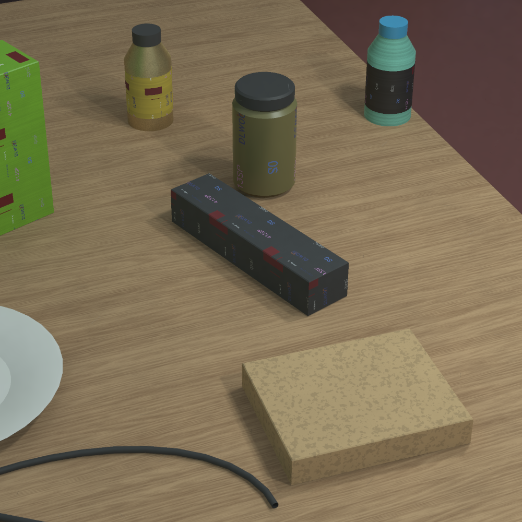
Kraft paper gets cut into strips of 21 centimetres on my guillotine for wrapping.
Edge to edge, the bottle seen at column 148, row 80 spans 4.9 centimetres.
